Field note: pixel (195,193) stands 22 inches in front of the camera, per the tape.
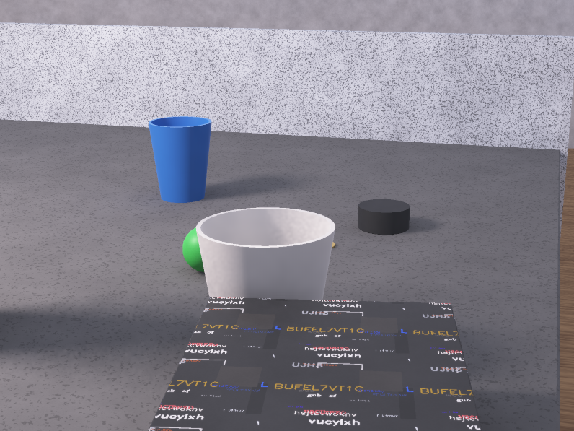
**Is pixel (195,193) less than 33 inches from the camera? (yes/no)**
yes

